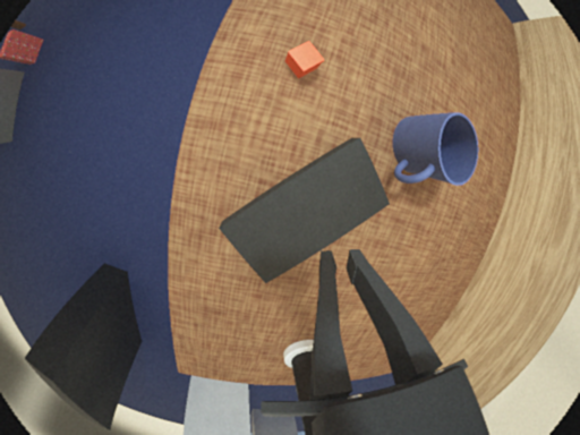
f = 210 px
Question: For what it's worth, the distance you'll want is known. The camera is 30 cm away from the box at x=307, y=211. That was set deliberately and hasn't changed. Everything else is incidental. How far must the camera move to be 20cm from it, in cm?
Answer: It works out to 10cm.

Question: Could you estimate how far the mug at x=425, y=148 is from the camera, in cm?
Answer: 24.2cm from the camera.

